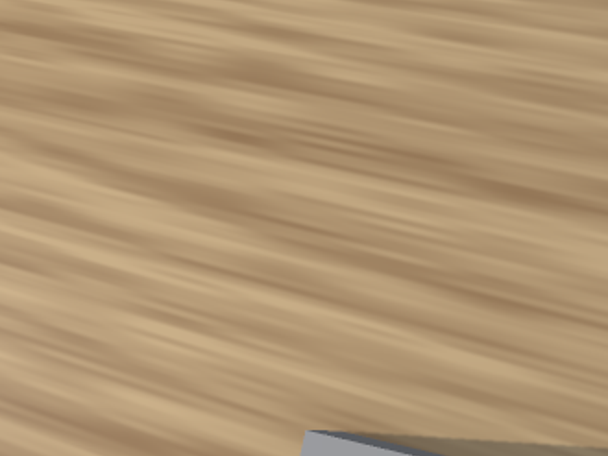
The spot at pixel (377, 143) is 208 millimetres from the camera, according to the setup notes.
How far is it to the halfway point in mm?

104 millimetres

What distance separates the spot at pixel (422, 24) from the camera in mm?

219 millimetres

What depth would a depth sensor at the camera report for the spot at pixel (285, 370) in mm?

190 millimetres

